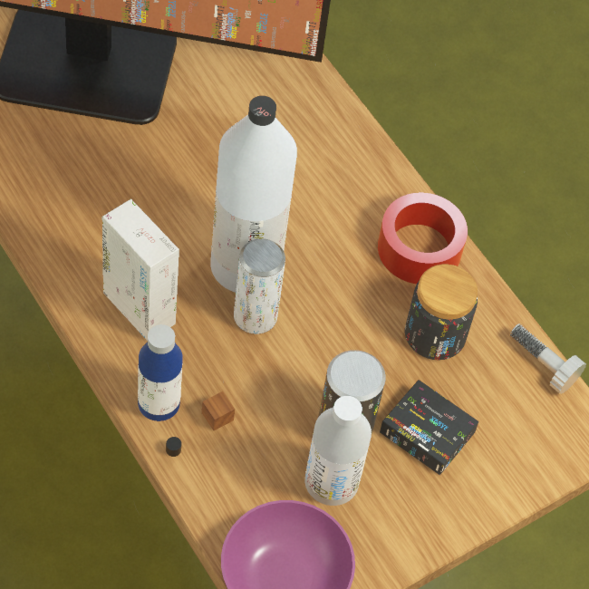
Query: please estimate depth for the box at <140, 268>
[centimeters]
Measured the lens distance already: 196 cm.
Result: No need to estimate: it's 196 cm.
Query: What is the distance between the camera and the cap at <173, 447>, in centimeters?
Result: That's 198 cm.
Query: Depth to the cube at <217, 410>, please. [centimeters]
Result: It's 200 cm away.
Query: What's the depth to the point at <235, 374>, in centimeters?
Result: 205 cm from the camera.
